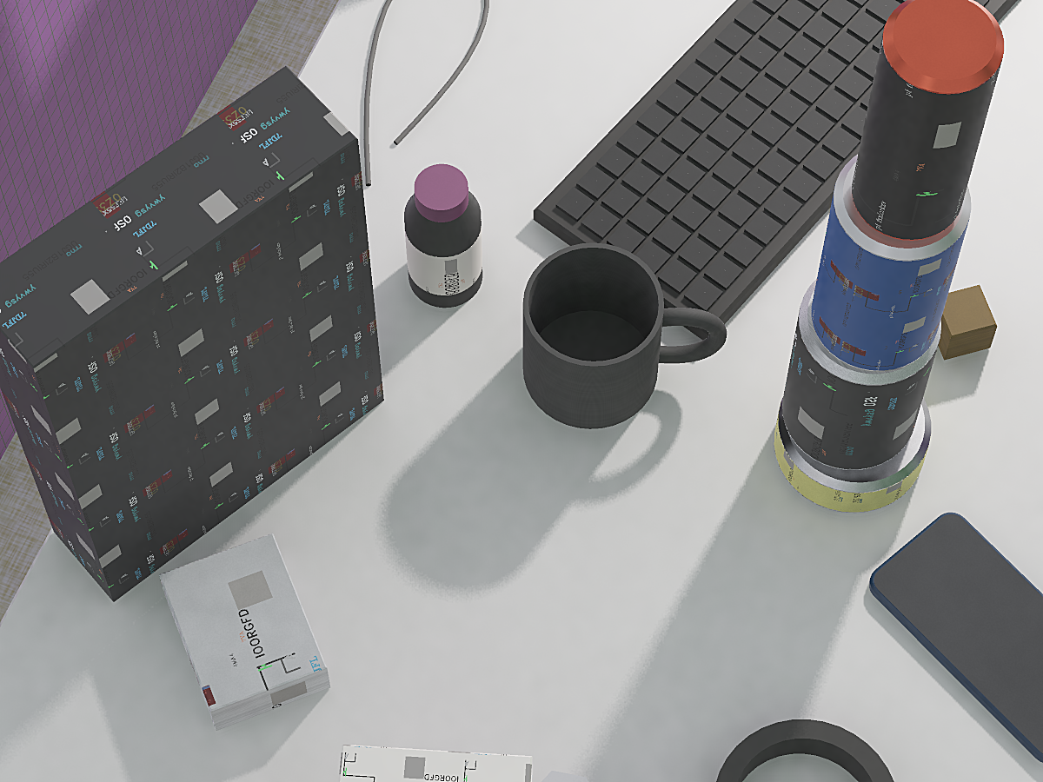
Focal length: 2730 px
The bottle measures 4.2 centimeters across.
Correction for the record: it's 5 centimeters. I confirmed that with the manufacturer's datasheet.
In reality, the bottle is 5 centimeters wide.
